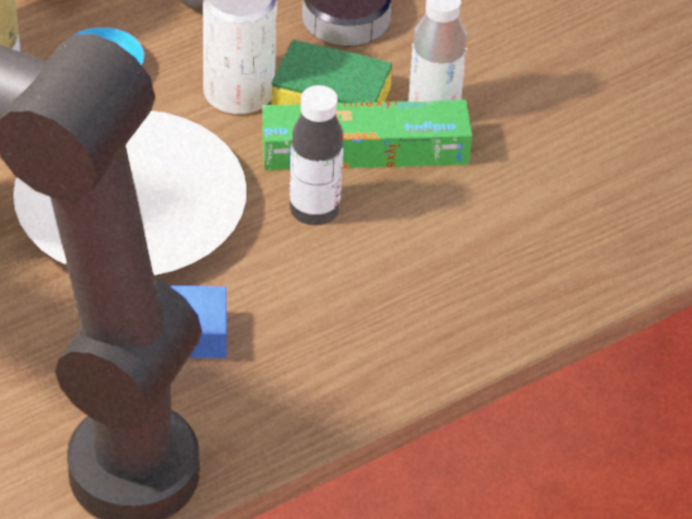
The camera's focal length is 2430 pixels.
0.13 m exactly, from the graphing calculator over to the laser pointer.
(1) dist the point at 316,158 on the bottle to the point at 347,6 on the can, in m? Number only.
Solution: 0.26
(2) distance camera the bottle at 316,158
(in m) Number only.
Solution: 2.11
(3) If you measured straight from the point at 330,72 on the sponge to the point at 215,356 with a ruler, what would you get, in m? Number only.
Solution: 0.34
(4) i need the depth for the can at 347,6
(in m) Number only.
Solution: 2.32
